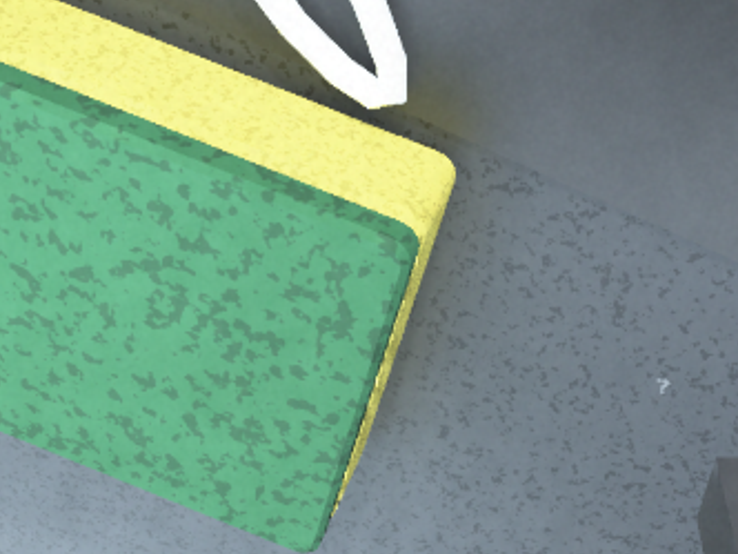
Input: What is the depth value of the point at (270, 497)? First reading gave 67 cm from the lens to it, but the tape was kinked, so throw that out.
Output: approximately 16.8 cm
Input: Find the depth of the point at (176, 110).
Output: approximately 14 cm
